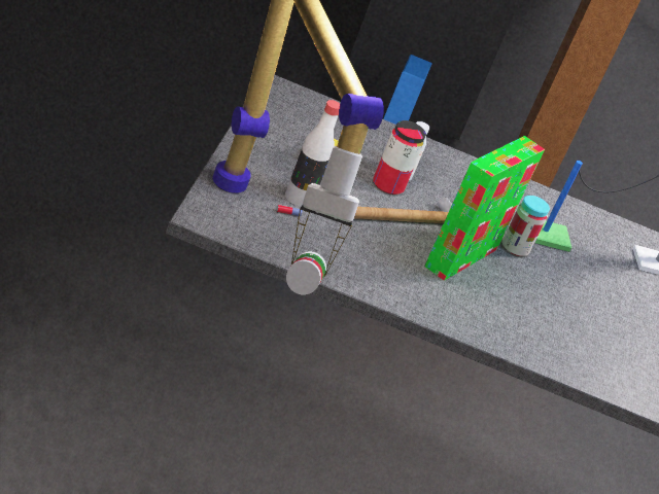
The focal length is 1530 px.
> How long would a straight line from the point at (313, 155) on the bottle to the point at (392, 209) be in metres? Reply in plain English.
Estimated: 0.23 m.
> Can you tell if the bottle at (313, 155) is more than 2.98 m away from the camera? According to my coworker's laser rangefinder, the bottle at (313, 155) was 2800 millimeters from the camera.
no
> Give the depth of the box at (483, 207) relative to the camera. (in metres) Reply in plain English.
That's 2.75 m.
